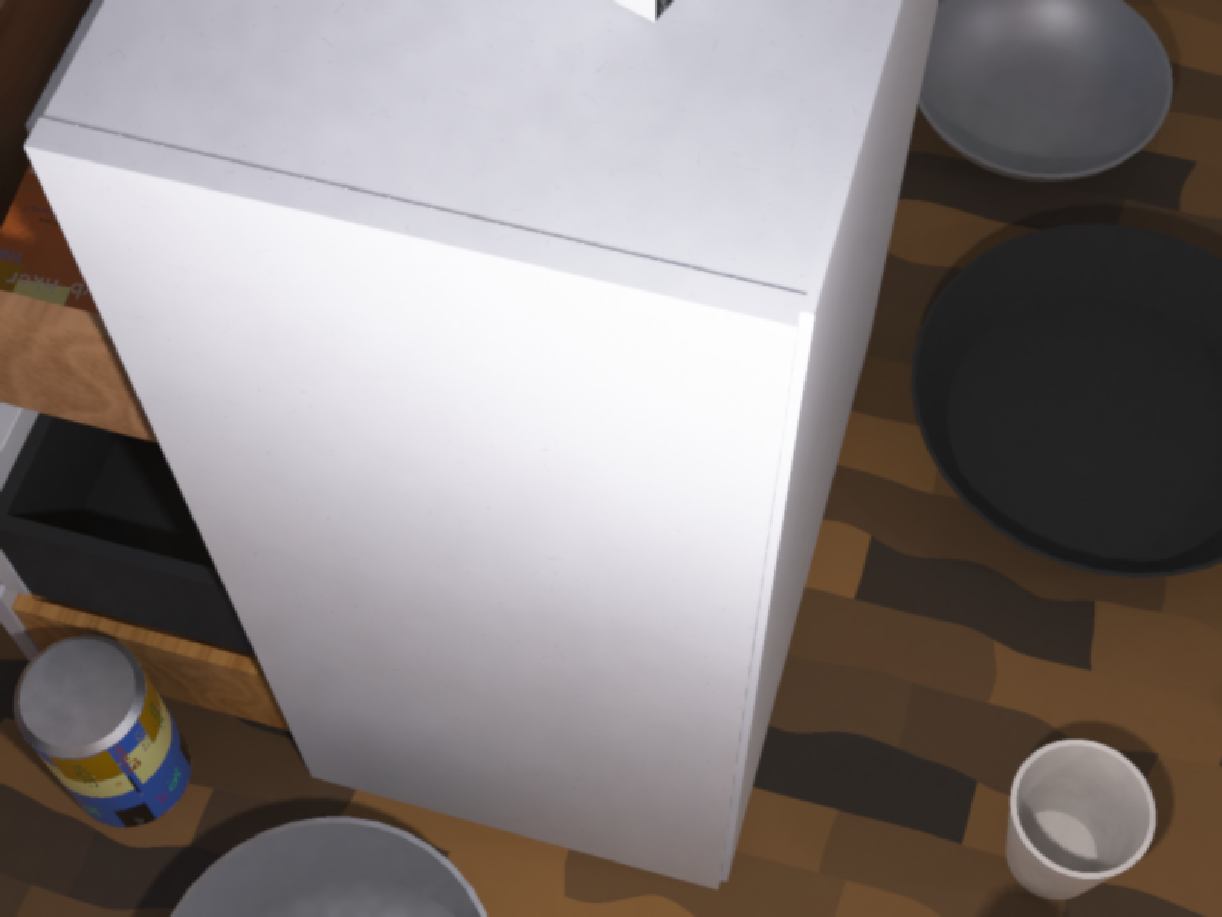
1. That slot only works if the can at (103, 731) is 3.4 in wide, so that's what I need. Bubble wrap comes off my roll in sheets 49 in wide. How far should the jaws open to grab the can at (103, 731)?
The can at (103, 731) has a width of 2.5 in.
